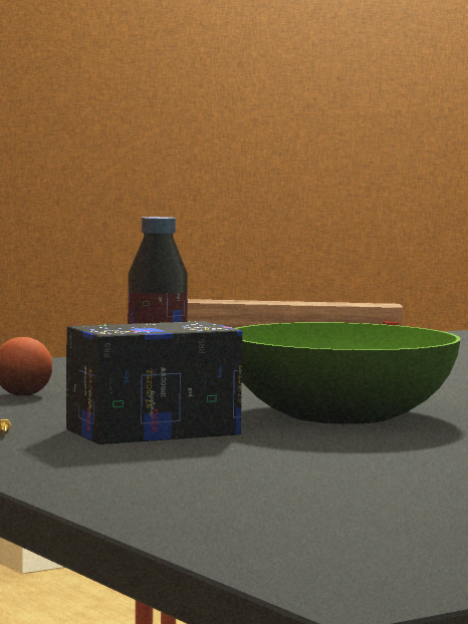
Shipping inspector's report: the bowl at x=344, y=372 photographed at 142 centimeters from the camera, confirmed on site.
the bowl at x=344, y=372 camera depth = 142 centimeters
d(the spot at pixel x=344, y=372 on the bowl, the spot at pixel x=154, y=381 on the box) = 17 centimeters
